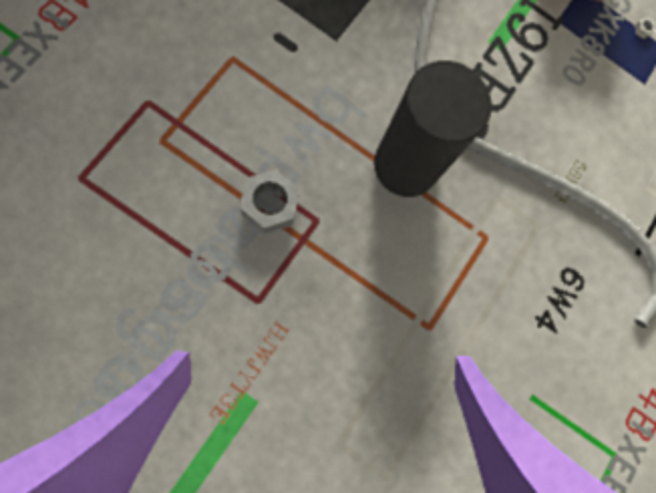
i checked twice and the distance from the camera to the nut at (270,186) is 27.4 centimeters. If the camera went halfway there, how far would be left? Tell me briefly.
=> That would be 13.7 centimeters.
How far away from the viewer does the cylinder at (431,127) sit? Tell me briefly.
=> The camera is 21.5 centimeters from the cylinder at (431,127).
